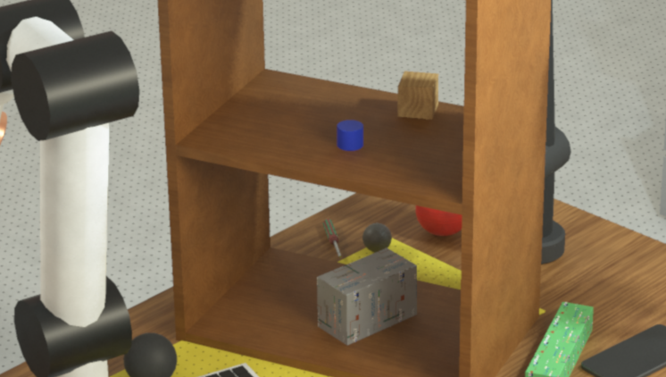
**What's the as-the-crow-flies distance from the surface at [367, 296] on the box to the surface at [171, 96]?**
38 cm.

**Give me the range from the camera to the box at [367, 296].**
286 cm.

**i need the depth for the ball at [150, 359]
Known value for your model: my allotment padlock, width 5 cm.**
277 cm.

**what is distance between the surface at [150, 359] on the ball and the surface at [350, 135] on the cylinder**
39 cm.

